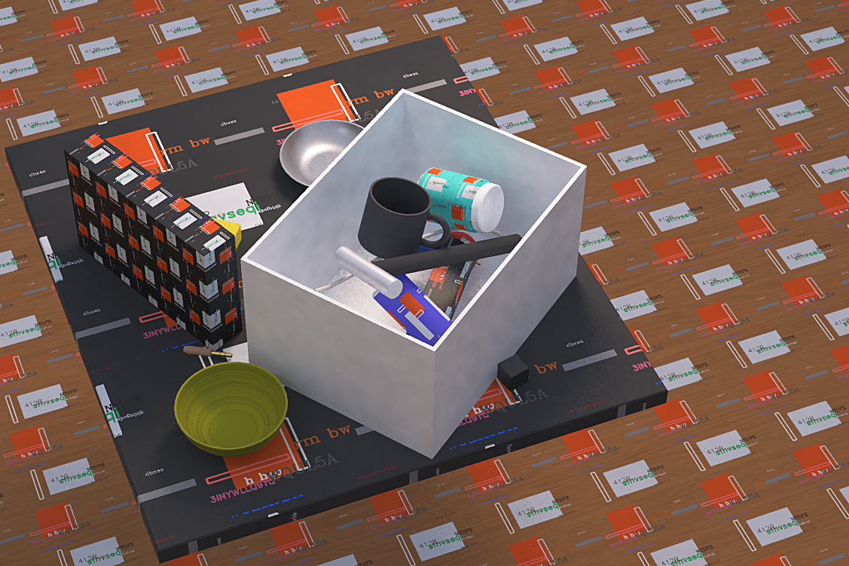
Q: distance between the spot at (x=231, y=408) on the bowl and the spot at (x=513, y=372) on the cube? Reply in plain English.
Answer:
From the spot at (x=231, y=408) on the bowl to the spot at (x=513, y=372) on the cube it is 0.39 m.
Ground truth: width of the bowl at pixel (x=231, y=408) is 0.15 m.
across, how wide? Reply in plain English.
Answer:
In reality, the bowl at pixel (x=231, y=408) is 0.15 m wide.
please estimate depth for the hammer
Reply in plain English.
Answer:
Seen from the camera, the hammer lies at a depth of 2.62 m.
